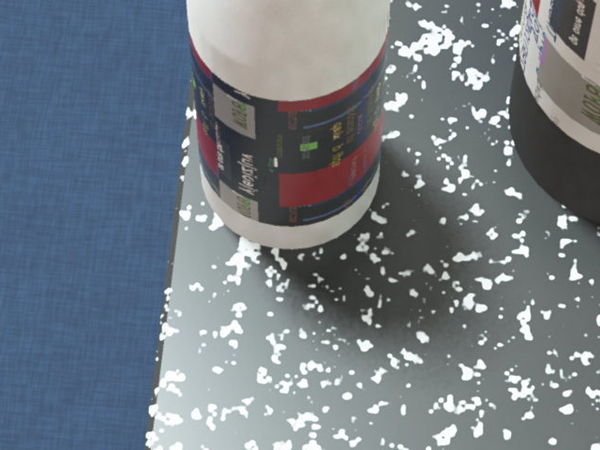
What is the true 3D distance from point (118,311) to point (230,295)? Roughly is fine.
About 90 centimetres
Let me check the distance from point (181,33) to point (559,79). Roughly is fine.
About 105 centimetres
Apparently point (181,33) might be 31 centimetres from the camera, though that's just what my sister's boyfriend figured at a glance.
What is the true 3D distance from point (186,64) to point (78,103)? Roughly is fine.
About 8 centimetres
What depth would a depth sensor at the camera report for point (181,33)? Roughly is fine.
About 167 centimetres
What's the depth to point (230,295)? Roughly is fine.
About 68 centimetres
